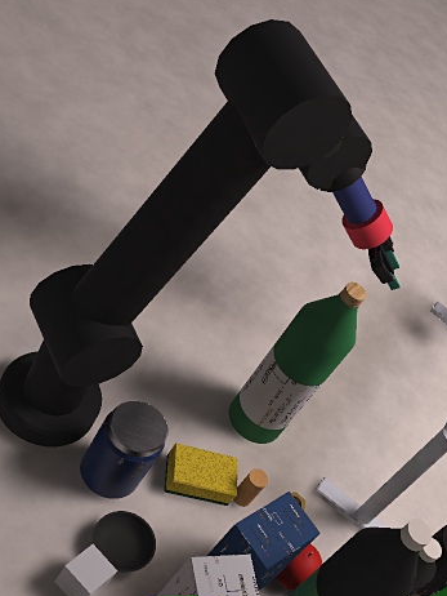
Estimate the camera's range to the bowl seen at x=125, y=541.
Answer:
114.9 cm
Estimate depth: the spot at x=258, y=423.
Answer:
130.4 cm
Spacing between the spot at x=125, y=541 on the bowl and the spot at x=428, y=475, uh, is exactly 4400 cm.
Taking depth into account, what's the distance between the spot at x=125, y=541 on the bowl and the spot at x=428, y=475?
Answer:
About 53.7 cm, going by the photo. Is 4400 cm a typo?
